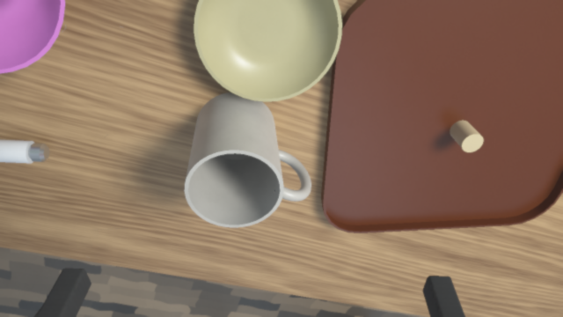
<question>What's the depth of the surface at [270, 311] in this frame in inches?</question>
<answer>74.4 inches, roughly.</answer>
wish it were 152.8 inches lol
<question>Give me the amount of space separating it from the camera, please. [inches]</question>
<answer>Approximately 74.4 inches.</answer>
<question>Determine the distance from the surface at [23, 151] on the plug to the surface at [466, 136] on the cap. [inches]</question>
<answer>Approximately 17 inches.</answer>
